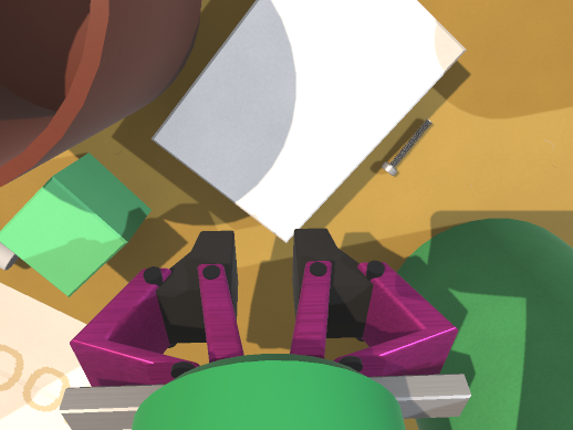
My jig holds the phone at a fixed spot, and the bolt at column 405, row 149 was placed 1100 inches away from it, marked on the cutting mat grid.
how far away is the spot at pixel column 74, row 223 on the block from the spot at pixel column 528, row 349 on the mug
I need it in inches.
Approximately 5.4 inches
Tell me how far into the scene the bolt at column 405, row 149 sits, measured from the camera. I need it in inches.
About 6.8 inches, going by the photo. Is 1100 inches a typo?
